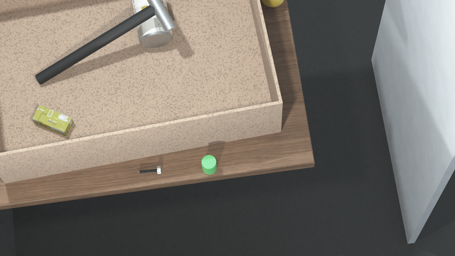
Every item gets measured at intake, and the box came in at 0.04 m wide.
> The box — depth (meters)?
2.32 m
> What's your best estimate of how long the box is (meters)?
0.08 m
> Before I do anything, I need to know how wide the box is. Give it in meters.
0.04 m
